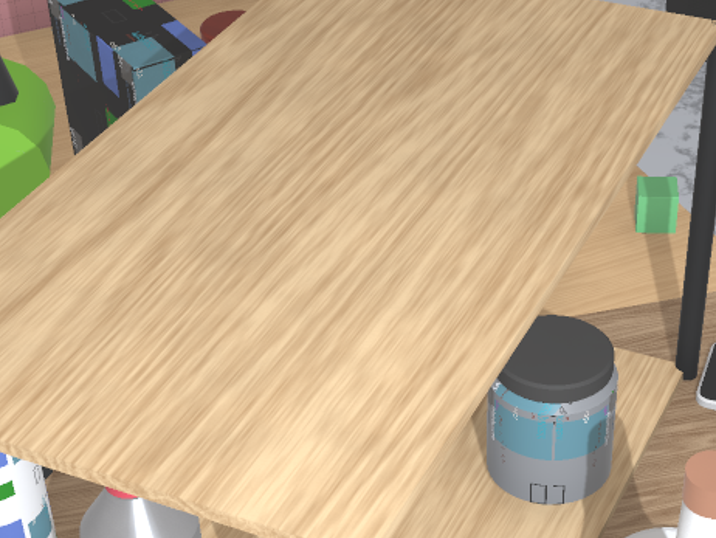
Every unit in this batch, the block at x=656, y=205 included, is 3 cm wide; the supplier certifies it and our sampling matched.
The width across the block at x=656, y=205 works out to 3 cm.
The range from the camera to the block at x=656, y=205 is 115 cm.
